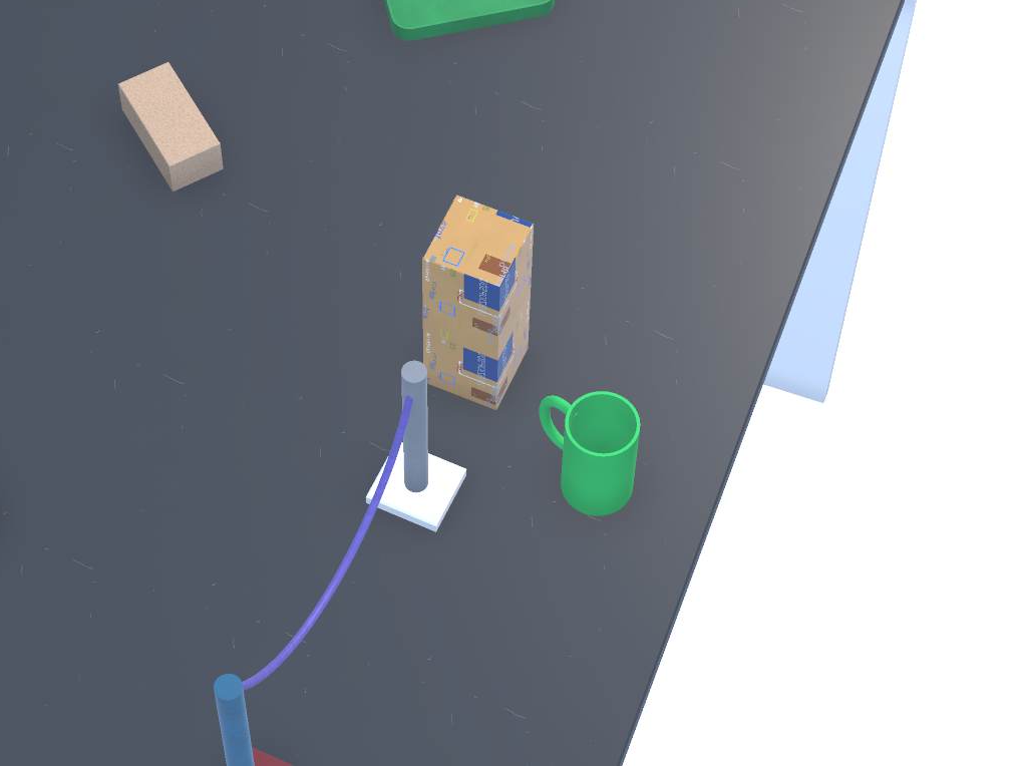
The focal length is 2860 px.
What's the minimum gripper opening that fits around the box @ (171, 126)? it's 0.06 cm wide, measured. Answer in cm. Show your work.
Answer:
0.06 cm can't be right, so I'll go by the picture.
Depth ≈ 274.3 cm
Edges: (143, 142), (197, 109)
Apparent span = √((197 − 143)² + (142 − 109)²) = 63 px
Actual span = depth × apparent span / focal length = 274.3 × 63 / 2860 = 6.0 cm
